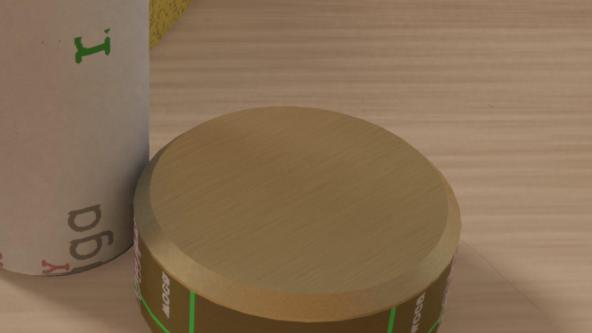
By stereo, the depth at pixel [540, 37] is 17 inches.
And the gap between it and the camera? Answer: 17 inches
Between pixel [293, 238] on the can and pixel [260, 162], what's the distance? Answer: 1.2 inches
